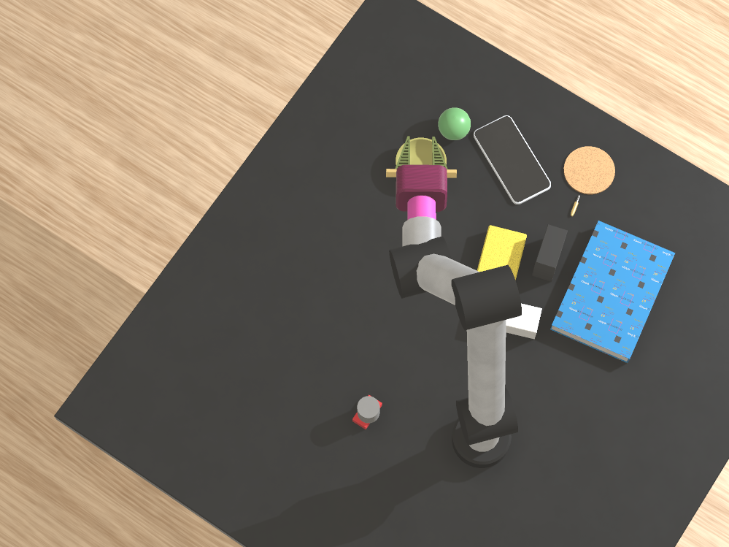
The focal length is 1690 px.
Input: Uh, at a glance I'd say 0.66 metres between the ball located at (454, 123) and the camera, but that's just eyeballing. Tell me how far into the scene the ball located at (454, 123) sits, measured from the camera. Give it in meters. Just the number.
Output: 2.91
